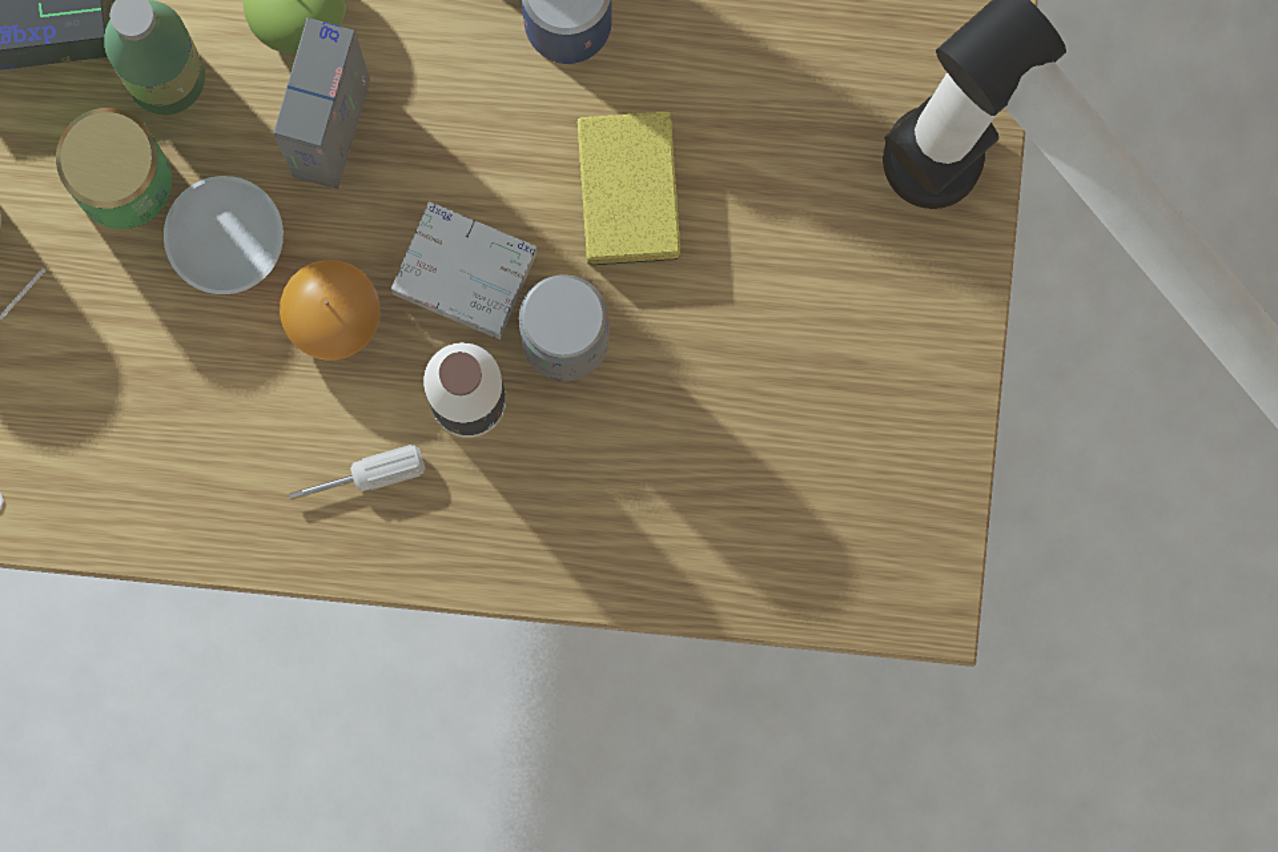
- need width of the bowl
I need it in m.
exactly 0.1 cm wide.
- 0.1 cm can't be right. It looks like about 0.1 metres.
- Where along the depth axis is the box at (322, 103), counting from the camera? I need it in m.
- 3.1 metres
